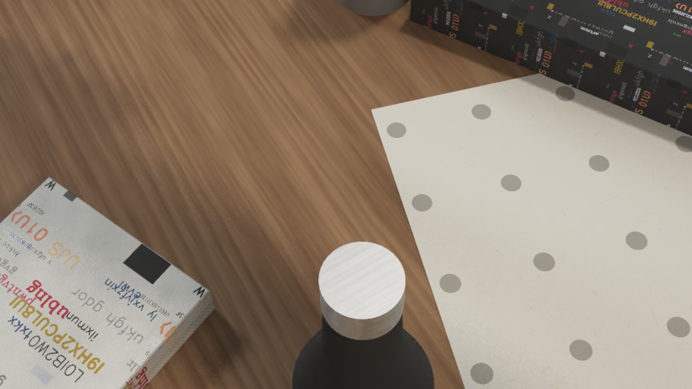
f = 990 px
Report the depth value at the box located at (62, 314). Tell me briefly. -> Along the camera's viewing axis, the box located at (62, 314) is 568 millimeters out.
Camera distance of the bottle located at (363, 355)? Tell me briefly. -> The camera is separated from the bottle located at (363, 355) by 364 millimeters.
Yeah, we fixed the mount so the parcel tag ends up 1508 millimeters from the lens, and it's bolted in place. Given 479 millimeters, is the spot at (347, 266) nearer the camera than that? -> yes
